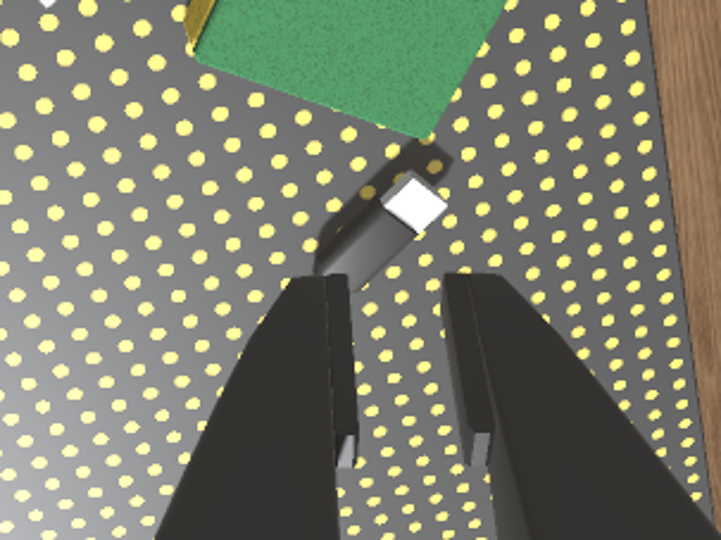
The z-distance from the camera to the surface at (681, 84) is 1233 mm.
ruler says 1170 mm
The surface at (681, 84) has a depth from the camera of 1170 mm.
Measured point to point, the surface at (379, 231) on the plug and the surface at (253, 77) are 90 mm apart.
